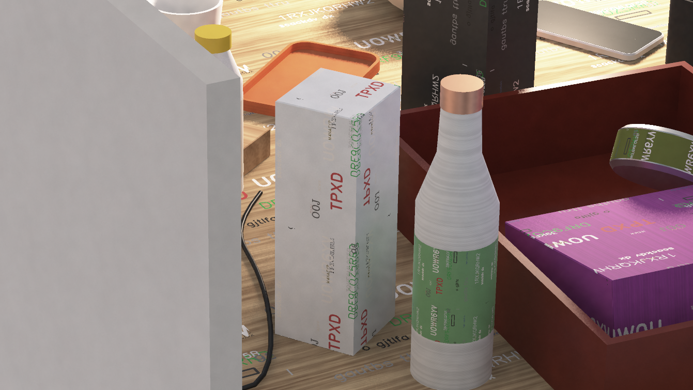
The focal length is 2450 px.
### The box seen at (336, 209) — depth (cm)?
176

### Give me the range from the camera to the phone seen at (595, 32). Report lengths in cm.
234

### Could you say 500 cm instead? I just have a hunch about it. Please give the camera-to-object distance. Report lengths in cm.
234

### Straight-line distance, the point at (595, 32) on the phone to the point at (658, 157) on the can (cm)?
44

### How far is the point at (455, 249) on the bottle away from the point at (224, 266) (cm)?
39

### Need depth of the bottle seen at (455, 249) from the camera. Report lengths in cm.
172

